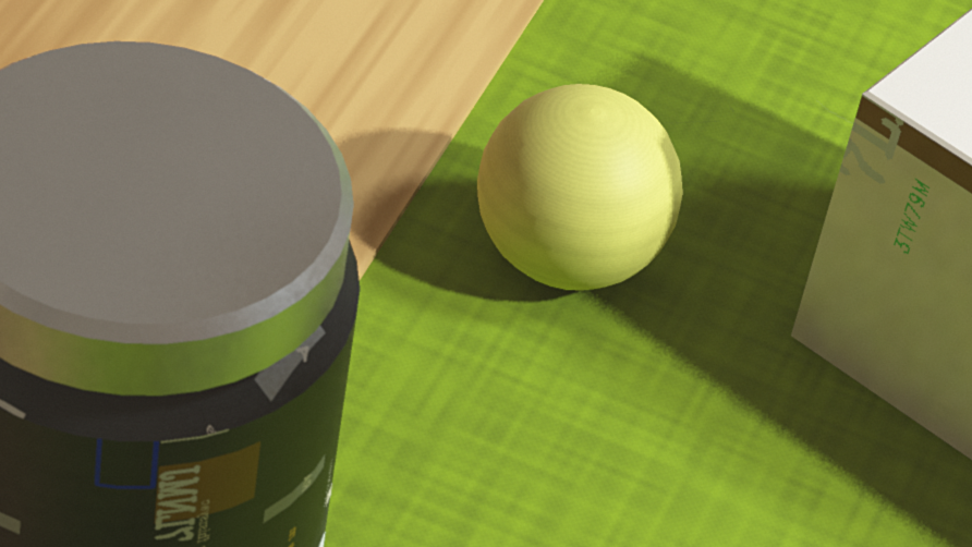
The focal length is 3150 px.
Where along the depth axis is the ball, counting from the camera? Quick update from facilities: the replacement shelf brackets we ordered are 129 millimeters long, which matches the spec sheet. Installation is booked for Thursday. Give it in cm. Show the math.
Physical size ≈ 4.2 cm
Opposite edges: (493, 135), (666, 239)
Size in pixels = √((666 - 493)² + (239 - 135)²) = 202 px
Distance = focal length × physical size / size in pixels = 3150 × 4.2 / 202 = 65.5 cm
